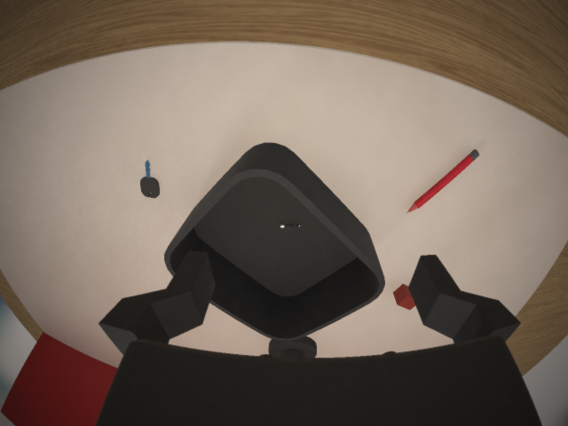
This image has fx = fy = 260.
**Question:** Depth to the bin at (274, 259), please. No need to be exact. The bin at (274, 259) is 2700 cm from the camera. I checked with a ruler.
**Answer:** Roughly 33 cm. The 2700 cm figure must have the wrong number or unit.

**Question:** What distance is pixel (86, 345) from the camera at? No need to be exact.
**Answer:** around 60 cm

